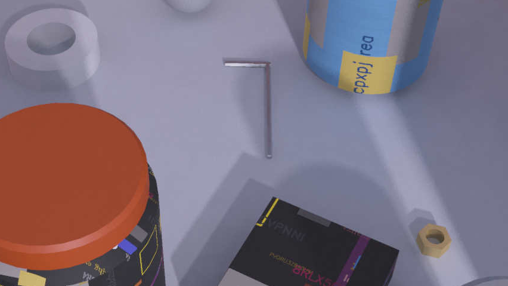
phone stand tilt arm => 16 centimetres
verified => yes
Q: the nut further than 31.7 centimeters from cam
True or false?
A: True.
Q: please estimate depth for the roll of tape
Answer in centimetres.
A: Roughly 56 centimeters.
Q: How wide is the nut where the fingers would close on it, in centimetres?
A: Roughly 1.8 centimeters.
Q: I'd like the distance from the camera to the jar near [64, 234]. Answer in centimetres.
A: Roughly 32.1 centimeters.
